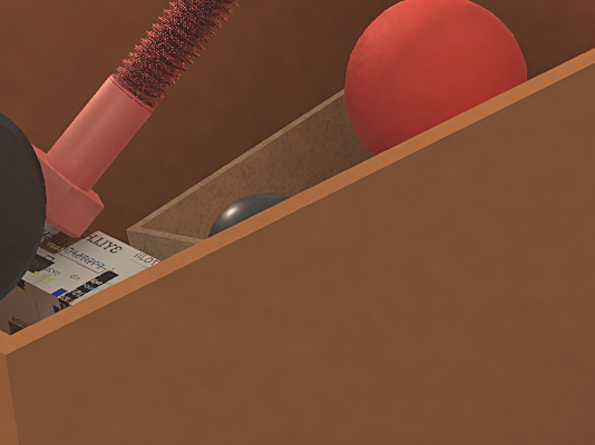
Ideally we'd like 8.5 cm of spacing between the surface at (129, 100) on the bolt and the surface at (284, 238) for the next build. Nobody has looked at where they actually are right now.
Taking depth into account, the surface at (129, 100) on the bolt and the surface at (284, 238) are 15 cm apart.
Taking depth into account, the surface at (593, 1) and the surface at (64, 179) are 24.6 cm apart.
